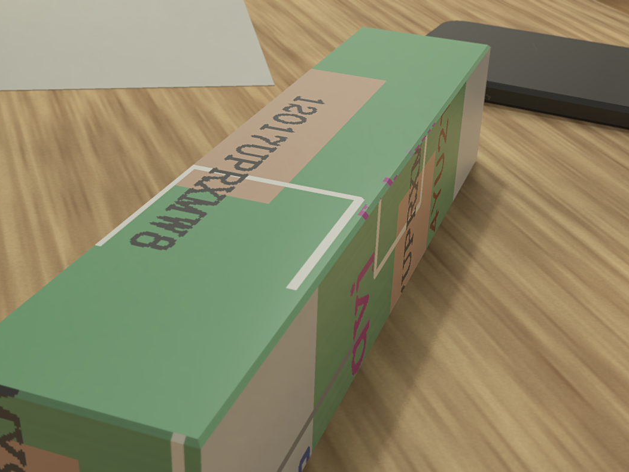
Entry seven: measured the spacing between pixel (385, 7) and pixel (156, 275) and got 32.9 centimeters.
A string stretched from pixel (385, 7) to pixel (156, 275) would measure 32.9 centimeters.
